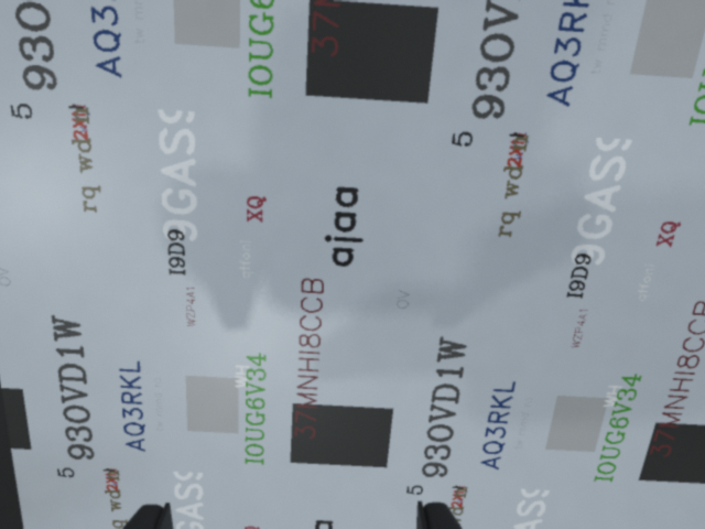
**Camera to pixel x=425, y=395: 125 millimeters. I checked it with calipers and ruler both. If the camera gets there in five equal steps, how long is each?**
25 millimeters

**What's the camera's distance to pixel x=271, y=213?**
110 millimeters

